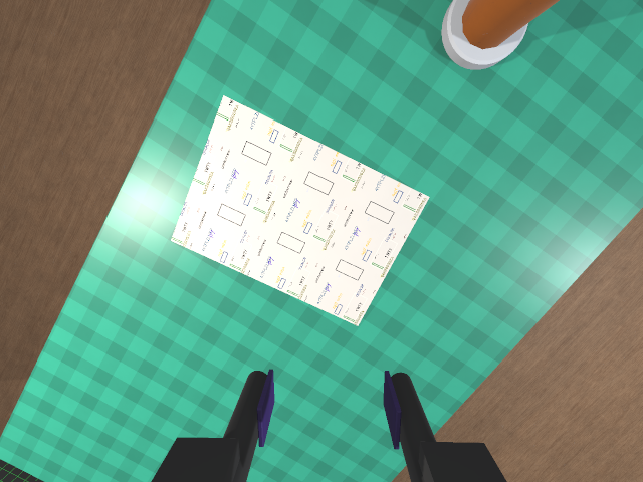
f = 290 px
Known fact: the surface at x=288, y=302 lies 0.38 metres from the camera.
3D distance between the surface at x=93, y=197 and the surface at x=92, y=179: 0.07 metres
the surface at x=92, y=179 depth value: 1.07 metres
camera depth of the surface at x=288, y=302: 0.38 metres
